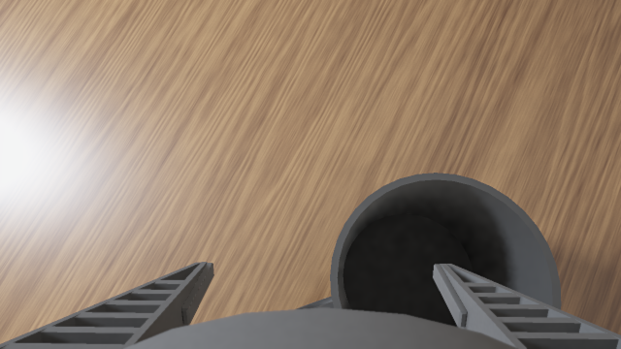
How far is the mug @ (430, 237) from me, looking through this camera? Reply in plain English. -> Roughly 24.7 cm.
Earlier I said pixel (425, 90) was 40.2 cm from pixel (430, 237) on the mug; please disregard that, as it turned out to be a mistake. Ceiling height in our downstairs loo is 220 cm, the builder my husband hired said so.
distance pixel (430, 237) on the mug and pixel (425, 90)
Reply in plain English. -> Around 10.5 cm, point to point.
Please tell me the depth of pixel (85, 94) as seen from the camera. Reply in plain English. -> Approximately 30.5 cm.
